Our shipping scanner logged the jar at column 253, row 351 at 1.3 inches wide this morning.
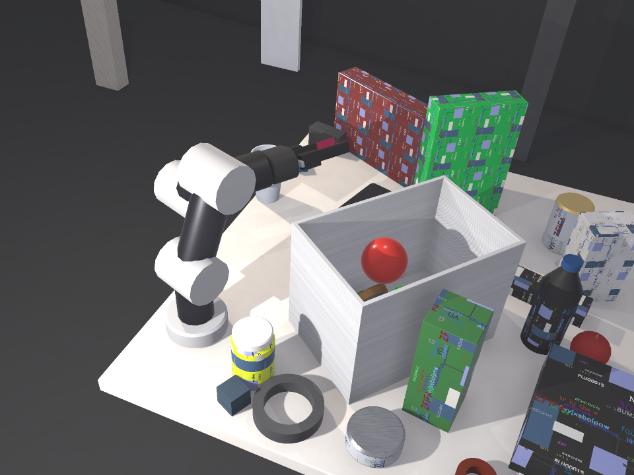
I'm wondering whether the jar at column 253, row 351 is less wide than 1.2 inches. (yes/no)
No
